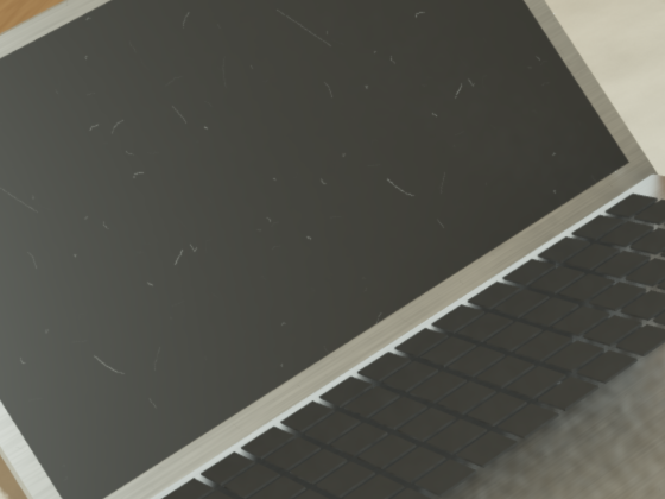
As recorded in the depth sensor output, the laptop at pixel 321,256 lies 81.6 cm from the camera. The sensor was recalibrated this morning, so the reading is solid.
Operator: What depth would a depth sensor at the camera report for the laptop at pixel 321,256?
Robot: The distance from the camera to the laptop at pixel 321,256 is 81.6 cm.
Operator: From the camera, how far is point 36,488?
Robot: The distance from the camera to point 36,488 is 75.8 cm.
